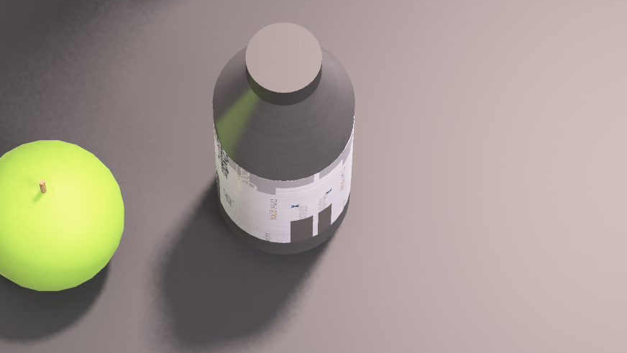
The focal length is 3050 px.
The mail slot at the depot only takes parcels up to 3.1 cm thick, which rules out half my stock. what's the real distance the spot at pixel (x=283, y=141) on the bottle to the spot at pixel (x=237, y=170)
3.8 cm

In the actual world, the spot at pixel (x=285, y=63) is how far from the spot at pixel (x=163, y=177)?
15.6 cm

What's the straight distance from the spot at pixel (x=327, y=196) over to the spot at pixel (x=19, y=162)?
12.9 cm

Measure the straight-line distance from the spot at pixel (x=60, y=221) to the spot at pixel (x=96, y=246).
2 cm

